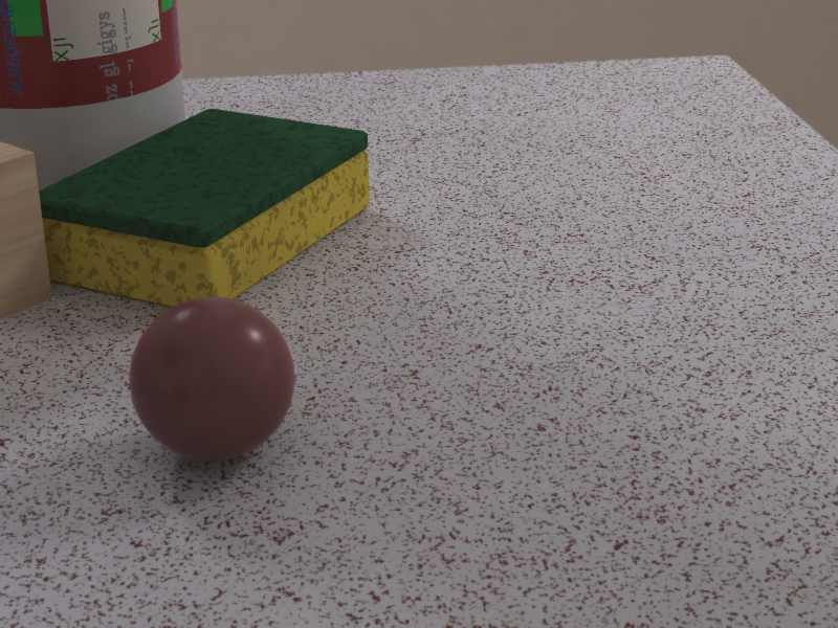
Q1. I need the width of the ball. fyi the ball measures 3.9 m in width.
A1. 3.9 m can't be right. It looks like about 3.9 cm.

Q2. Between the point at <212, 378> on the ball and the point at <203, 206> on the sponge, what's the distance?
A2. 11.5 cm.

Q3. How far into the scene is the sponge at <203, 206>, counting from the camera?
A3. 44.9 cm.

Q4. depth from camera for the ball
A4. 34.6 cm.

